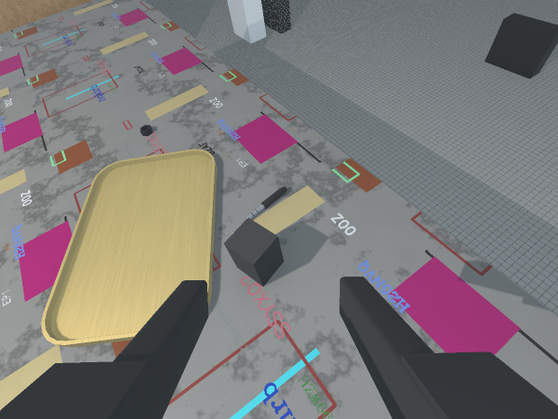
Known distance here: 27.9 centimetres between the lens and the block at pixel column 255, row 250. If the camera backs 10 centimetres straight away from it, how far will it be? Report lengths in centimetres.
37.9 centimetres.
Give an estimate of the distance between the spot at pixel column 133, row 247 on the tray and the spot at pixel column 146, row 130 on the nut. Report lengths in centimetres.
21.9 centimetres.
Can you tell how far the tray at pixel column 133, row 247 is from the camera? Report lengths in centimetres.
36.2 centimetres.
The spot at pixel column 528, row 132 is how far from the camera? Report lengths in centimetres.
127.7 centimetres.
